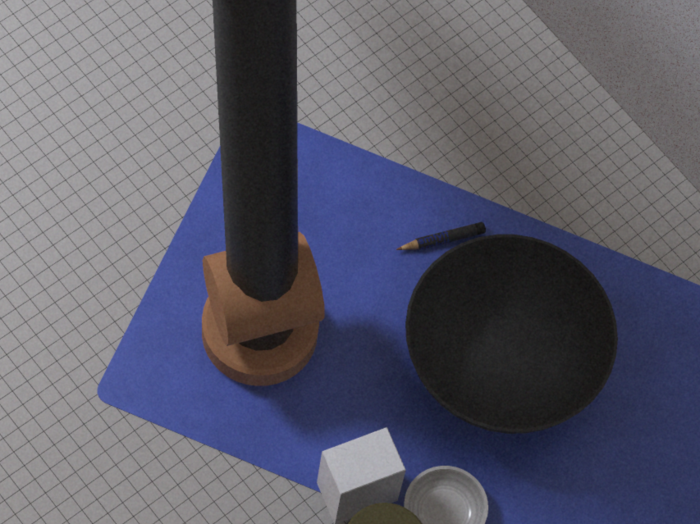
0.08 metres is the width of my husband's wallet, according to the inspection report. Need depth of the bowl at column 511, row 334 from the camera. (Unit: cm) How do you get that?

Physical size ≈ 19.5 cm
Edge pixels: (406, 334), (616, 334)
Size in the image = 616 - 406 = 210 px
Focal length ≈ 2240 px
Depth = focal length * physical size / size in the image = 2240 * 19.5 / 210 = 208.0 cm
